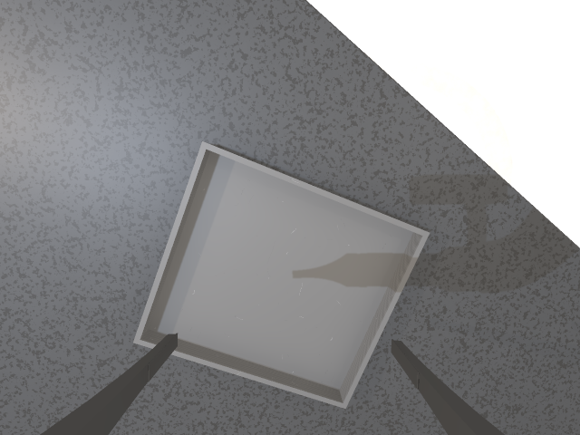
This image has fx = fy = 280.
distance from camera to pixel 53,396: 28 centimetres
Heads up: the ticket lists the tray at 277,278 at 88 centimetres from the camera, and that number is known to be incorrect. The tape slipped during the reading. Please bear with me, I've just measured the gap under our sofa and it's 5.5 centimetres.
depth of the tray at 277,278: 27 centimetres
